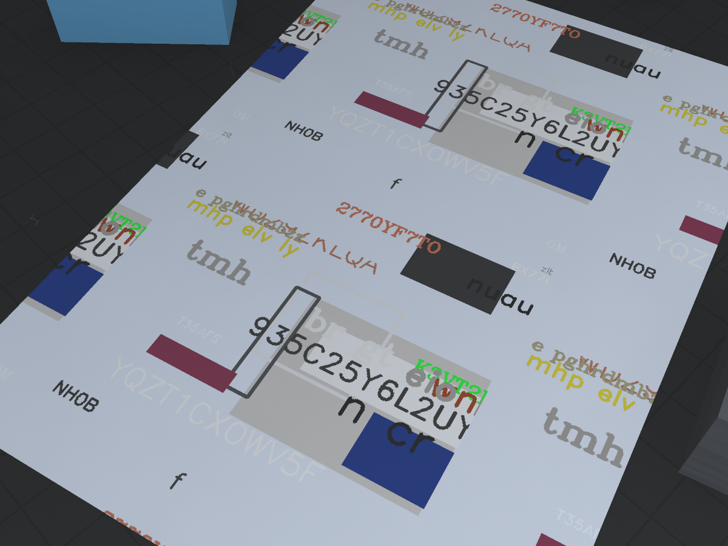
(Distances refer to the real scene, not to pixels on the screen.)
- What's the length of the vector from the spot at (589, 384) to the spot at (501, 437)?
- The segment joining the spot at (589, 384) and the spot at (501, 437) has a length of 37mm.
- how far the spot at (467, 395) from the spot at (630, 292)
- The direct distance between the spot at (467, 395) and the spot at (630, 292) works out to 75mm.
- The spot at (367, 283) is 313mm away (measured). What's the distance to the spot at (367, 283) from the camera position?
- Seen from the camera, the spot at (367, 283) lies at a depth of 313mm.
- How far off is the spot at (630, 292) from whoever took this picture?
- Seen from the camera, the spot at (630, 292) lies at a depth of 310mm.
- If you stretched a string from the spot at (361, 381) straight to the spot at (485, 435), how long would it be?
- The vector from the spot at (361, 381) to the spot at (485, 435) has a length of 45mm.
